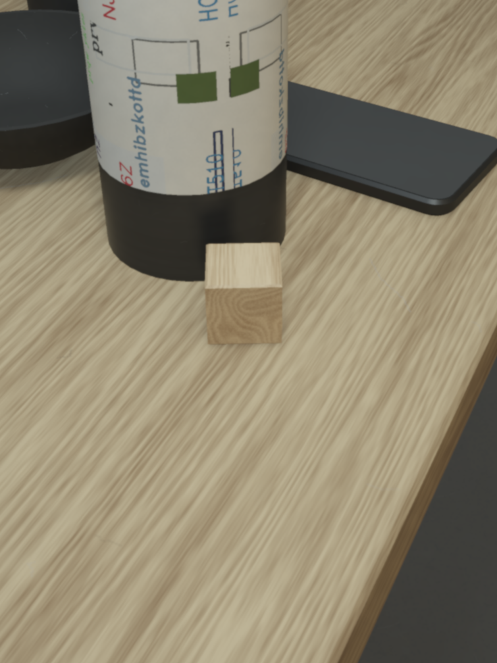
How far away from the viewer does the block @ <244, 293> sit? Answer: About 35.1 centimeters from the camera.
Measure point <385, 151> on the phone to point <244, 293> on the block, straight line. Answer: They're about 14.4 centimeters apart.
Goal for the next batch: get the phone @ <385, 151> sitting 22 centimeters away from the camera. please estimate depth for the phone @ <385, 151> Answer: Its depth is about 45.9 centimeters.
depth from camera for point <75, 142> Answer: It's 44 centimeters away.
